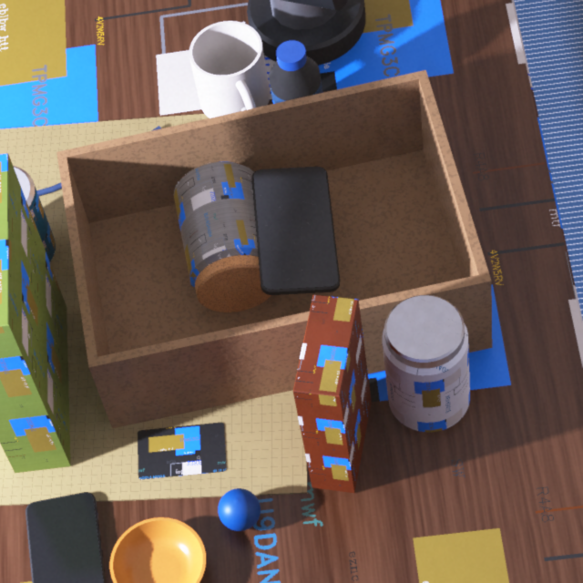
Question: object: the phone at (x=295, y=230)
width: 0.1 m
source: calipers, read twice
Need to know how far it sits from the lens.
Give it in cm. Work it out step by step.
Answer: Physical span = 10.0 cm (as stated)
Opposite edges: (256, 234), (333, 227)
Apparent span = √((333 - 256)² + (234 - 227)²) = 77 px
Focal length ≈ 1790 px
Distance from the camera = focal length × physical span / apparent span = 1790 × 10.0 / 77 = 232.5 cm
